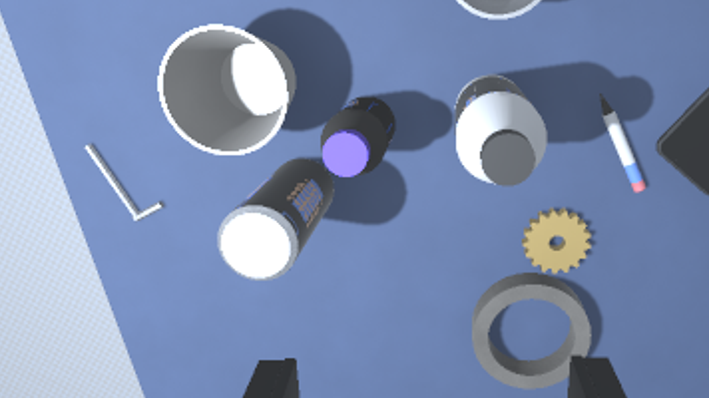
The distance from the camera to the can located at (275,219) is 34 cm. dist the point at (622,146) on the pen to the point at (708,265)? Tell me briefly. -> Straight line: 11.9 cm.
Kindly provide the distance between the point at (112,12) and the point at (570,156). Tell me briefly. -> Straight line: 33.3 cm.
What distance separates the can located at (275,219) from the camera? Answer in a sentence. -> No need to estimate: it's 34 cm.
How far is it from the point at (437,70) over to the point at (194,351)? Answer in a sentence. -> I get 29.9 cm.
